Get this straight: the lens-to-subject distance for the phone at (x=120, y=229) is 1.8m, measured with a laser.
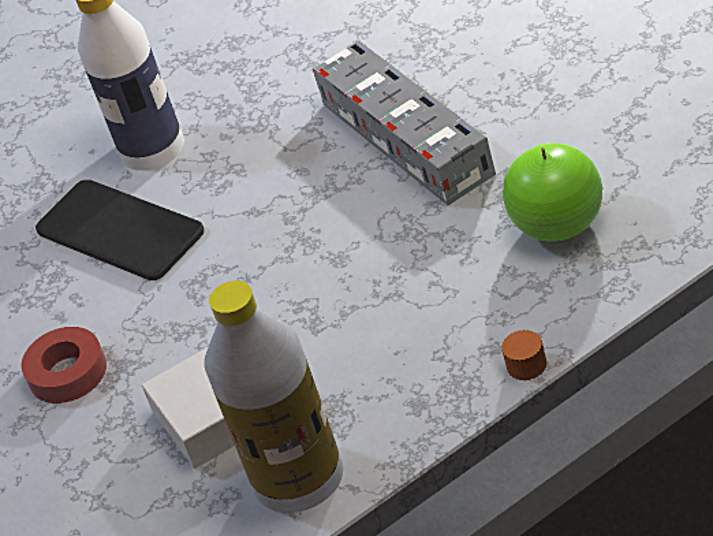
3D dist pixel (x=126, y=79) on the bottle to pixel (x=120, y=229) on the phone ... 0.11m
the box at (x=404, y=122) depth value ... 1.76m
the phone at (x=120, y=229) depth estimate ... 1.8m
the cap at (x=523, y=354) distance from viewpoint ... 1.59m
